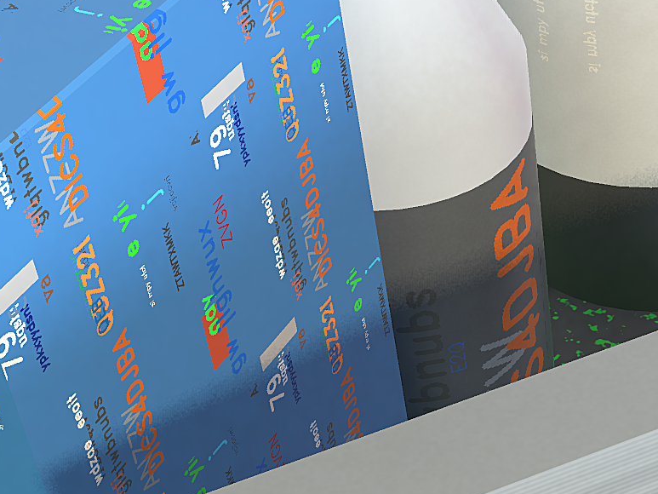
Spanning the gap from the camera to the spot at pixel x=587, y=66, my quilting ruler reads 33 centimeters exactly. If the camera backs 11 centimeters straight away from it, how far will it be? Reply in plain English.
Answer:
That would be 44 centimeters.
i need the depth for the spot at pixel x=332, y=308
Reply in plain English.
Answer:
Measured from the camera, the spot at pixel x=332, y=308 is 24.6 centimeters away.
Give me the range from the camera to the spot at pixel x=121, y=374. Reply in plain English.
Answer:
Relative to the camera, the spot at pixel x=121, y=374 sits at a depth of 20.5 centimeters.
